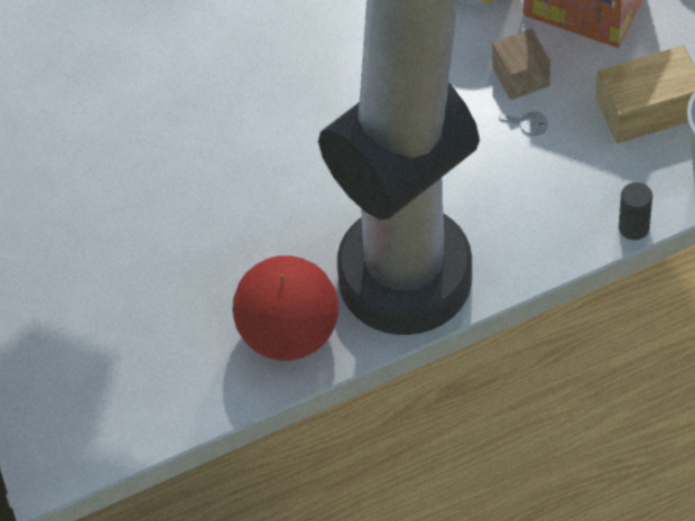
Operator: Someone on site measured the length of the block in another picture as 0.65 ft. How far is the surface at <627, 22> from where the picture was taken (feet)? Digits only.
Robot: 7.9
